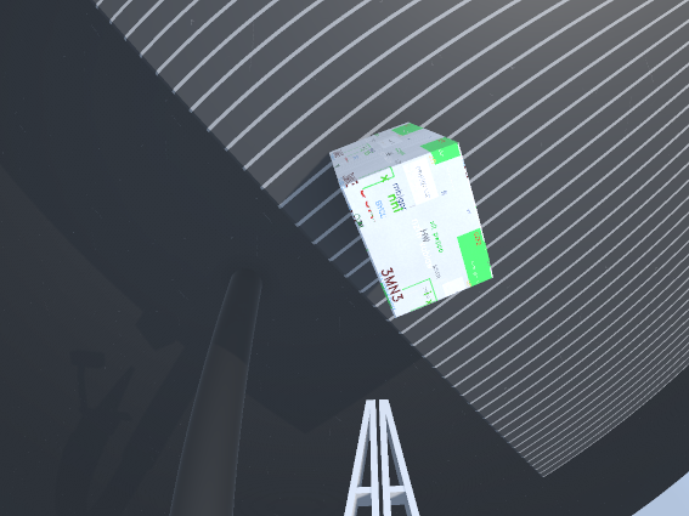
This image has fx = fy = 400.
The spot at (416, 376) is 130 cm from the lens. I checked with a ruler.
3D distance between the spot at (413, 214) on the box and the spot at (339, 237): 9.6 cm
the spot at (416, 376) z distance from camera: 130 cm
